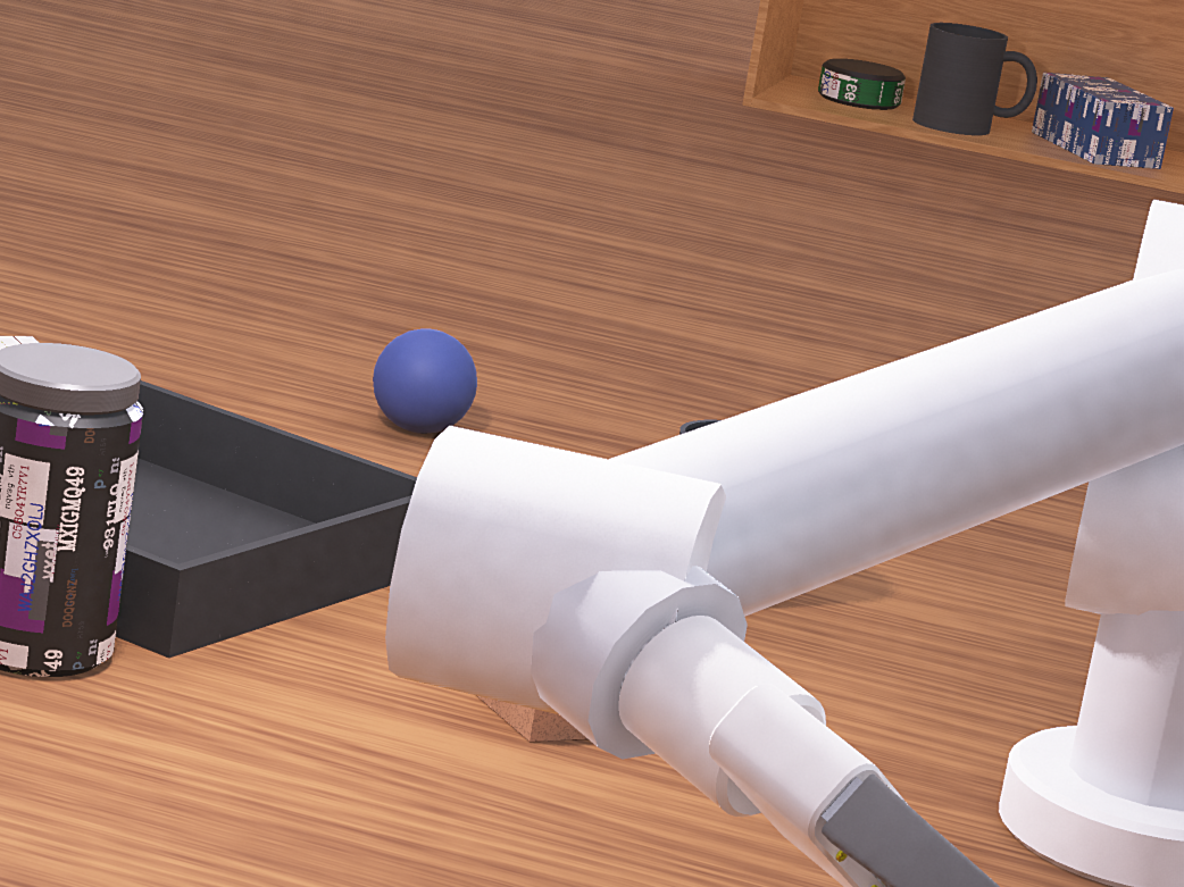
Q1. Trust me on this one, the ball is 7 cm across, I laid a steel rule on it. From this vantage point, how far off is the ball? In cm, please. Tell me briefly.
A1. Relative to the camera, the ball sits at a depth of 234 cm.

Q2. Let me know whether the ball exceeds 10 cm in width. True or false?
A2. False.

